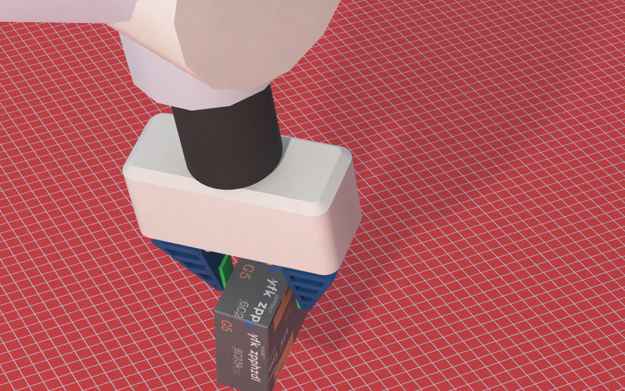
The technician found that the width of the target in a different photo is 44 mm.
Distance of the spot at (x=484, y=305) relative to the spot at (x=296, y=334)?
roughly 187 mm

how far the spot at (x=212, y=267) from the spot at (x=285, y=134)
roughly 361 mm

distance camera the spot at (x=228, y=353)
roughly 1033 mm

